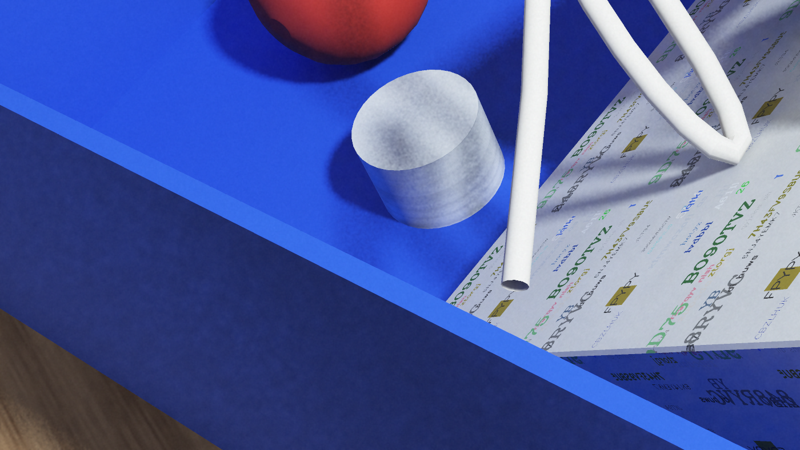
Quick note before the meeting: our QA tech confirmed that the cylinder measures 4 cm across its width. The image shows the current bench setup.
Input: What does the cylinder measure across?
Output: 4 cm
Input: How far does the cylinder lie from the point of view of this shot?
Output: 50 cm
